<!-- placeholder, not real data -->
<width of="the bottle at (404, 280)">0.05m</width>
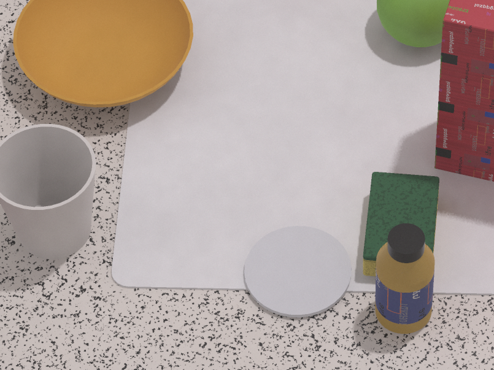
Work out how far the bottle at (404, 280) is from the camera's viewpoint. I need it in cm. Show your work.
Real size ≈ 4.7 cm
Endpoints: (376, 277), (433, 280)
Size in the image = √((433 - 376)² + (280 - 277)²) = 57 px
Focal length ≈ 2040 px
Distance from the camera = focal length × real size / size in the image = 2040 × 4.7 / 57 = 168.2 cm
